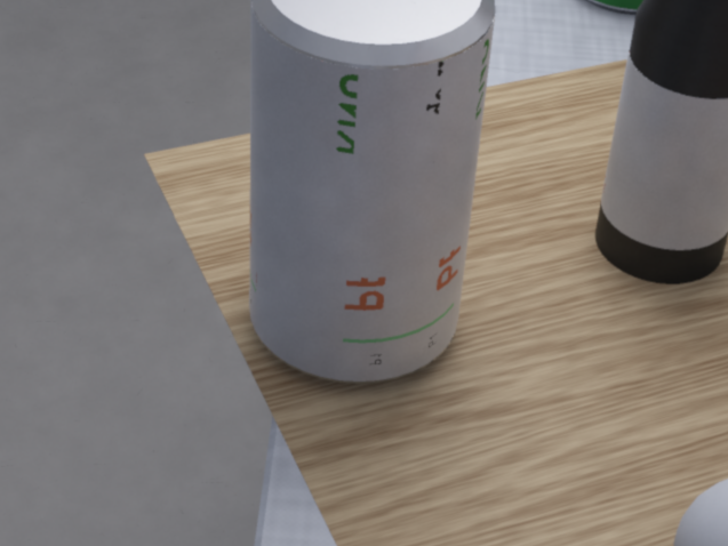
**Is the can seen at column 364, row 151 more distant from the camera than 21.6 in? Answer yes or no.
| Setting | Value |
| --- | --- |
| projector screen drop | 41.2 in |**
no

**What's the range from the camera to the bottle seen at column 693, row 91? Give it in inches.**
18.4

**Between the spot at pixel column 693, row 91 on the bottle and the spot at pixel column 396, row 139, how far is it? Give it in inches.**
4.3

